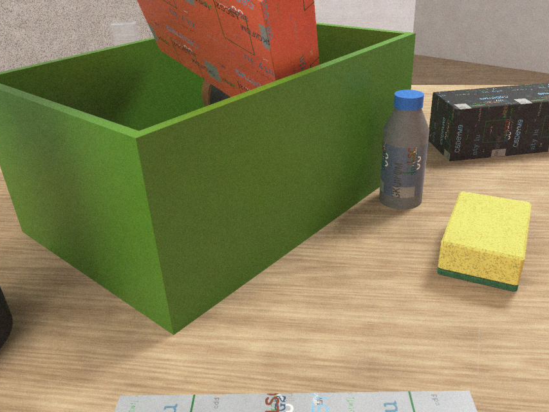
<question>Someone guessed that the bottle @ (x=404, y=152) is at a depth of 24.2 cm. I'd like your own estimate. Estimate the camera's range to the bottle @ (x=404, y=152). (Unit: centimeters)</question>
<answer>53.6</answer>
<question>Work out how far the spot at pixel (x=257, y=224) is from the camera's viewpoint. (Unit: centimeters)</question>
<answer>45.5</answer>
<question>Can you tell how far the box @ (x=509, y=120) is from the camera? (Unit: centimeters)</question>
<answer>65.4</answer>
